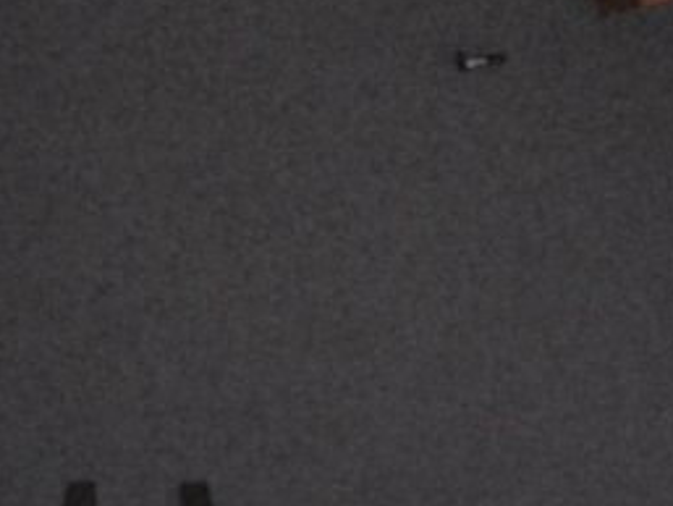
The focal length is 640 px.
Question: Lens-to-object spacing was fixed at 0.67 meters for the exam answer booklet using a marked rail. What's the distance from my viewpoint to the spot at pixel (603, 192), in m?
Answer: 0.258 meters.

